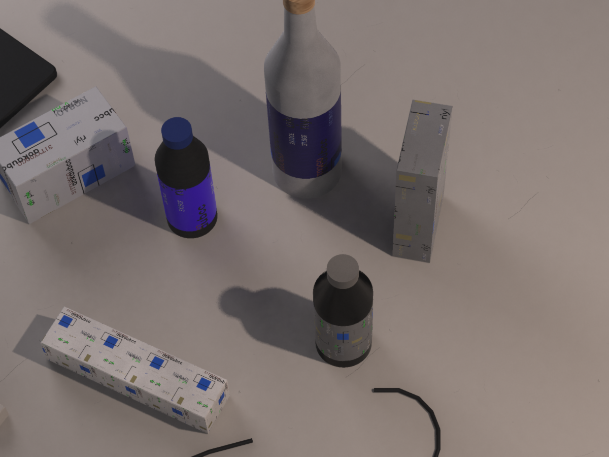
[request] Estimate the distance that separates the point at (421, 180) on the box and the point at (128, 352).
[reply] 0.34 meters
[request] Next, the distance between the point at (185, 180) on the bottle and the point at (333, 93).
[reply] 0.17 meters
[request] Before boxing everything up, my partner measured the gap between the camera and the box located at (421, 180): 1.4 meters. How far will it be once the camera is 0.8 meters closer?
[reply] 0.6 meters
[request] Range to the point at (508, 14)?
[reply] 1.7 meters
